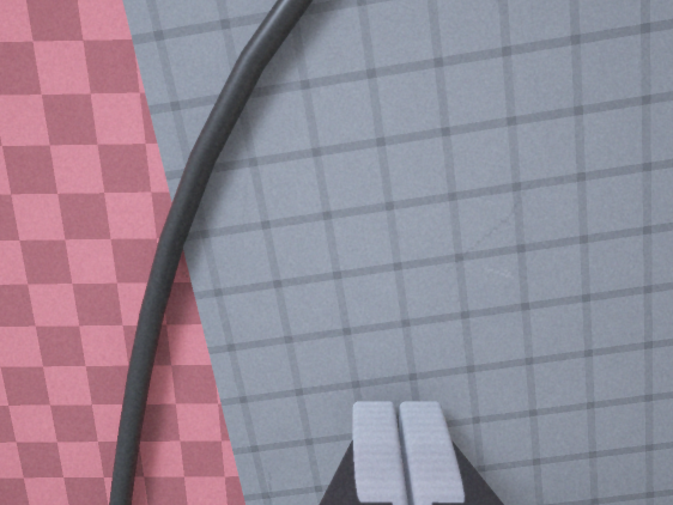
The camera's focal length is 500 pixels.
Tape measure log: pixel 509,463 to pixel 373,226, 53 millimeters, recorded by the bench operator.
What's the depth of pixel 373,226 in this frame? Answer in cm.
8.5 cm.
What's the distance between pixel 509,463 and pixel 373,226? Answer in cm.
5.3 cm.
